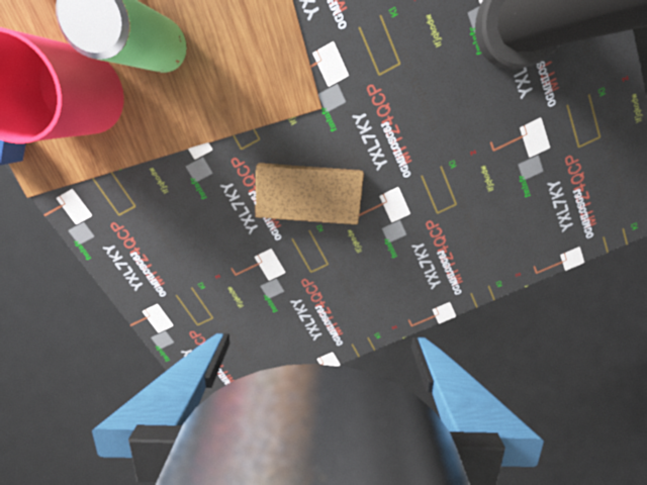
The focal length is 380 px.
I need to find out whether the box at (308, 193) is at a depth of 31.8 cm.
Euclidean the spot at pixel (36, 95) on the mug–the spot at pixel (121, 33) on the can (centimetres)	20.2
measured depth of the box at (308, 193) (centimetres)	43.9
